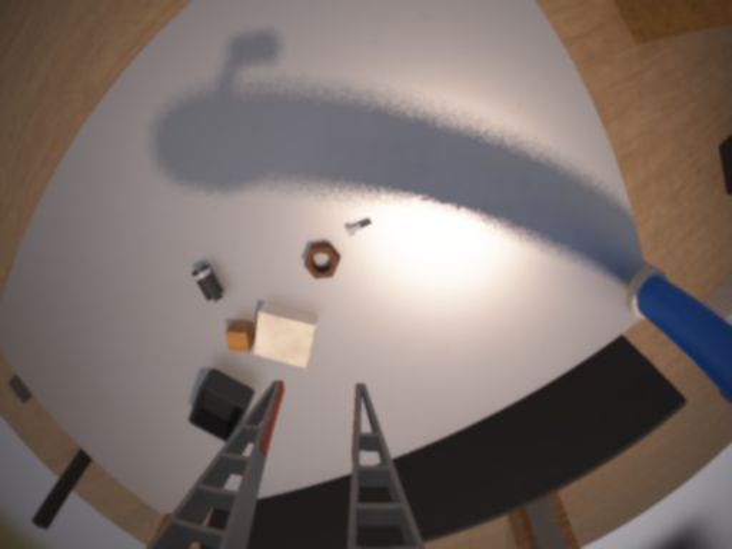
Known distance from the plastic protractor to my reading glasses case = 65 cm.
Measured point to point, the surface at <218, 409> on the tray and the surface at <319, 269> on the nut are 33.9 cm apart.
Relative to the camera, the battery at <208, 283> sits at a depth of 40.5 cm.
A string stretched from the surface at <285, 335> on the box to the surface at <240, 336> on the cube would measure 6.3 cm.
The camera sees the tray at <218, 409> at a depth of 51.9 cm.
